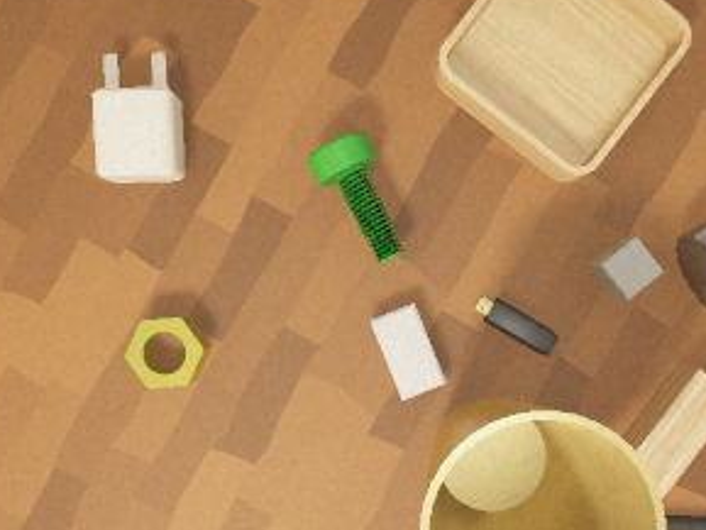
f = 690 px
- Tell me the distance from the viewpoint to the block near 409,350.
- 326 millimeters.
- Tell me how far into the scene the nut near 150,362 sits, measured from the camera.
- 333 millimeters.
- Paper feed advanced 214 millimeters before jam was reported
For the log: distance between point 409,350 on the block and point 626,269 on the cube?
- 109 millimeters.
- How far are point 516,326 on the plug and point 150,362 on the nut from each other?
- 178 millimeters.
